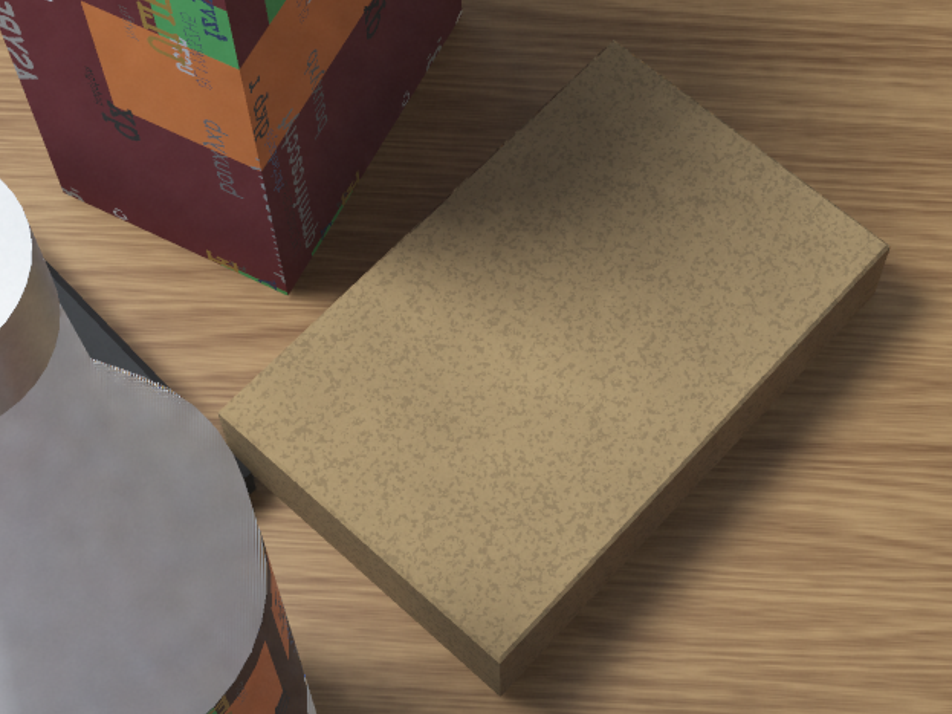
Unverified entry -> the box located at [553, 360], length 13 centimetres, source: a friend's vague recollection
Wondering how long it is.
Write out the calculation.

Depth ≈ 46.9 cm
Endpoints: (352, 562), (745, 139)
Size in the image = √((745 − 352)² + (562 − 139)²) = 577 px
Focal length ≈ 2080 px
Physical size = depth × size in the image ÷ focal length = 46.9 × 577 ÷ 2080 = 13.0 cm
